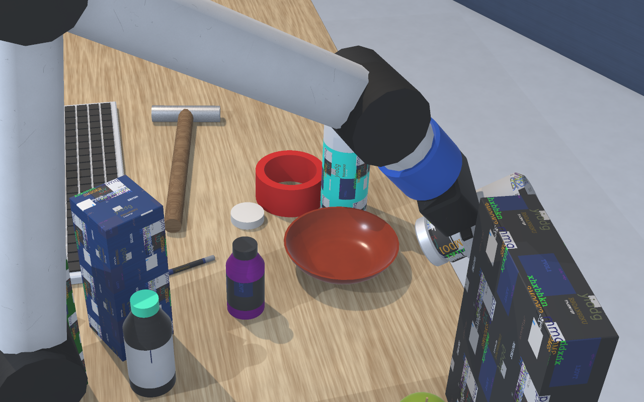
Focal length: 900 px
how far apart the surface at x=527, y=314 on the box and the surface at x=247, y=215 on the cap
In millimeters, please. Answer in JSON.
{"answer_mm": 578}
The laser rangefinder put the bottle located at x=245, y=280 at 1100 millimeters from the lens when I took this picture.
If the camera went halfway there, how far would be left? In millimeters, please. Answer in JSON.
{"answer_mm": 550}
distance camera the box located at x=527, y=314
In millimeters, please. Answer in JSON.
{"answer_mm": 780}
